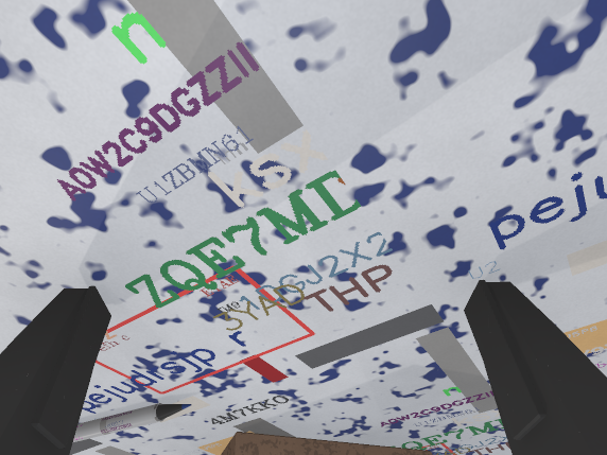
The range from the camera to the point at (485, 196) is 104 millimeters.
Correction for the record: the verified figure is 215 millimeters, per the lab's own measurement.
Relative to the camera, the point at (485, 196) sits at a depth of 215 millimeters.
